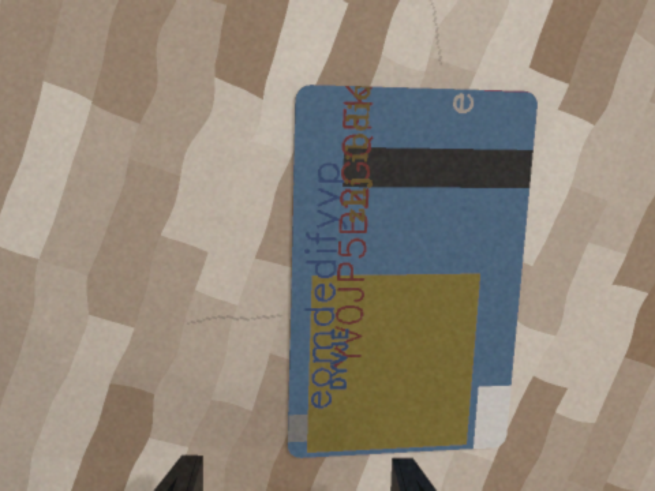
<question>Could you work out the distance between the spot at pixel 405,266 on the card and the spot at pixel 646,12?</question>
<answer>About 7.7 cm.</answer>
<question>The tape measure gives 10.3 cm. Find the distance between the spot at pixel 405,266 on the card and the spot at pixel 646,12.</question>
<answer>10.3 cm.</answer>
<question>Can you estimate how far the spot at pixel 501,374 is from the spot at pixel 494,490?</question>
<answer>About 4.2 cm.</answer>
